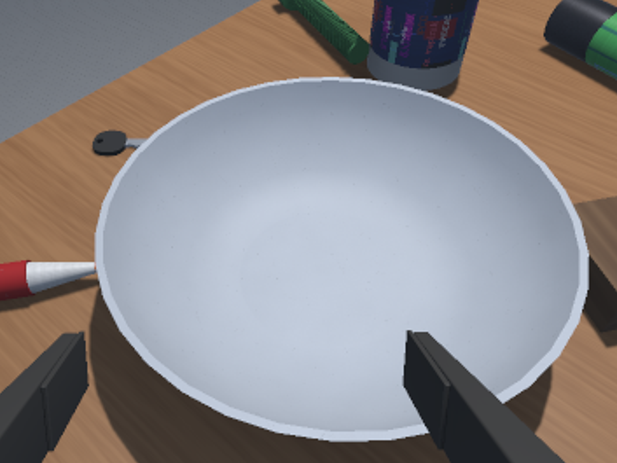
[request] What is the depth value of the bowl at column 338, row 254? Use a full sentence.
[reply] The z-distance from the camera to the bowl at column 338, row 254 is 27 centimeters.
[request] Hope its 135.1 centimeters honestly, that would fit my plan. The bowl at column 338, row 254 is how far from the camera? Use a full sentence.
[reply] The camera is separated from the bowl at column 338, row 254 by 27 centimeters.
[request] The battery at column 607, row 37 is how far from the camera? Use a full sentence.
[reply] Relative to the camera, the battery at column 607, row 37 sits at a depth of 36.1 centimeters.
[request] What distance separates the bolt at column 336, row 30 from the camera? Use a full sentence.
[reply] The z-distance from the camera to the bolt at column 336, row 30 is 37.6 centimeters.
